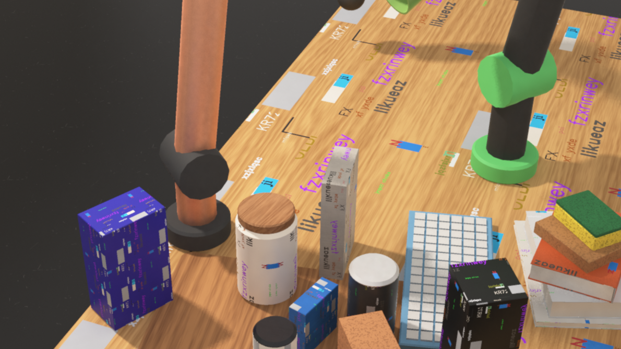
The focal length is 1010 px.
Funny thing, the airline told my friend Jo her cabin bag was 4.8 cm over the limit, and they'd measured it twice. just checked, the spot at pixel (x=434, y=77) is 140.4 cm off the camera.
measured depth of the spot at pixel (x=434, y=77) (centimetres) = 140.4
